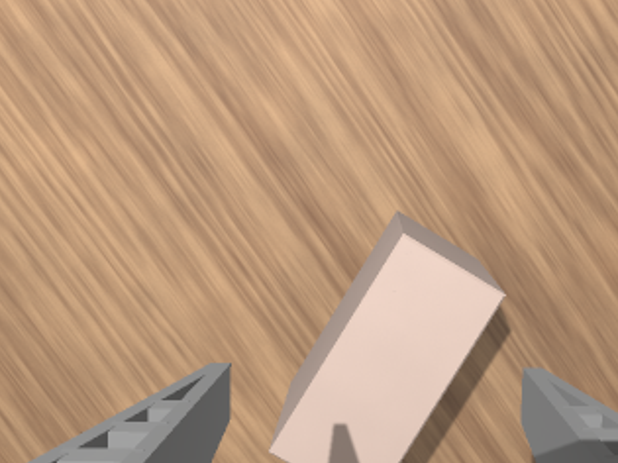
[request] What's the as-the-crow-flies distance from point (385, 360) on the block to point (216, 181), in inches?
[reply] 4.7 in.
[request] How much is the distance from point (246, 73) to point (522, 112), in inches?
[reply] 5.4 in.
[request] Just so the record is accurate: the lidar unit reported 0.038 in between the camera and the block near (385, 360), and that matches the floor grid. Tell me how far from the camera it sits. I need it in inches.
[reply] I think there's been a mix-up: it looks like 8.7 in, not 0.038 in.
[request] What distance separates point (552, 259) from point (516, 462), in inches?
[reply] 4.2 in.
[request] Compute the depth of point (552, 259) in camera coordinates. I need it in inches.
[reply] 10.5 in.
